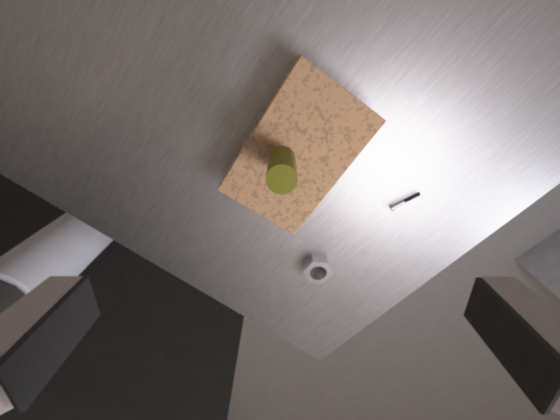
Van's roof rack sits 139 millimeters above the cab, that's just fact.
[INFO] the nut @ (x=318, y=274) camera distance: 366 millimeters
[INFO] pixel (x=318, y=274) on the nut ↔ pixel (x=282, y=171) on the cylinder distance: 194 millimeters
